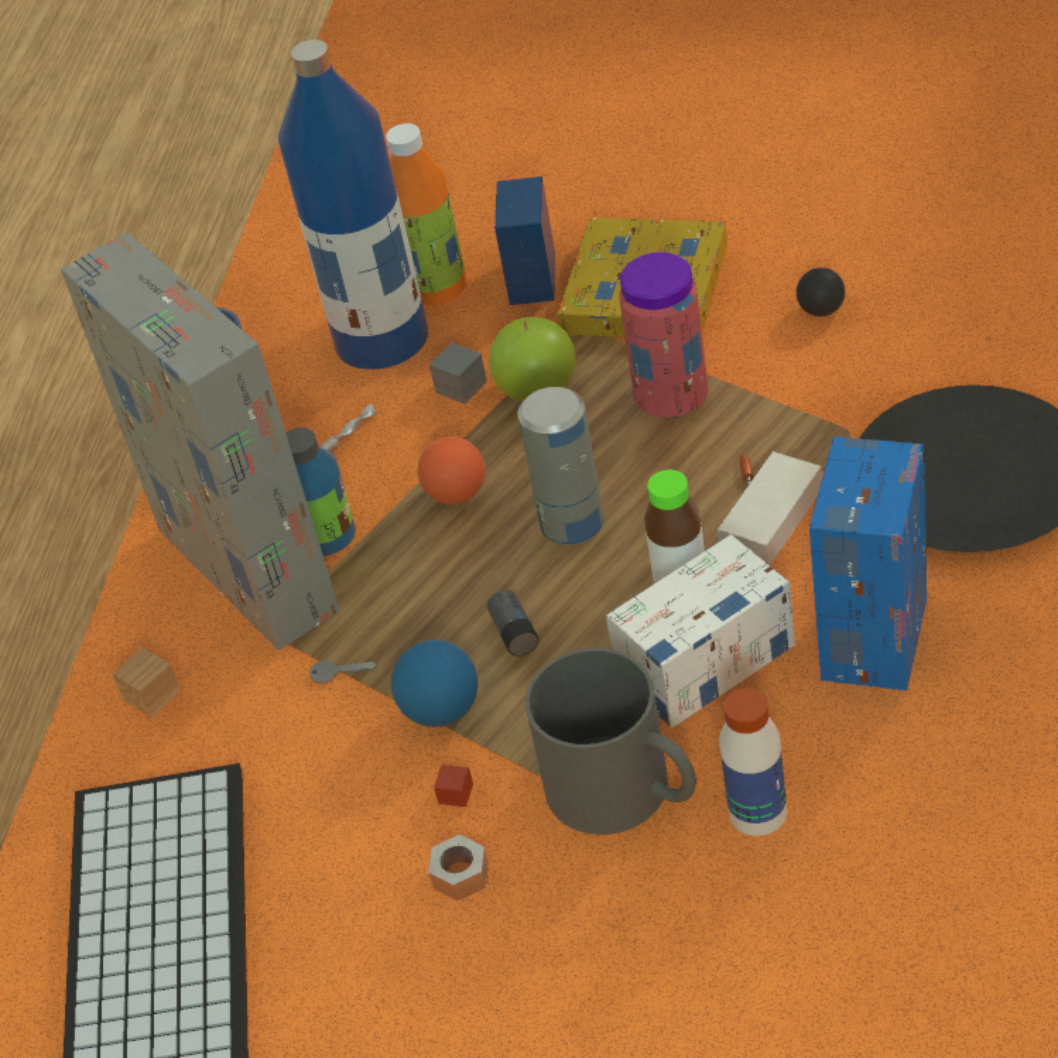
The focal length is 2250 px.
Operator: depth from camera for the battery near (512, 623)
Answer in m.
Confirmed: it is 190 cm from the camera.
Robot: The answer is 1.9 m.
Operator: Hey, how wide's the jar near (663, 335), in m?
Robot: 0.07 m
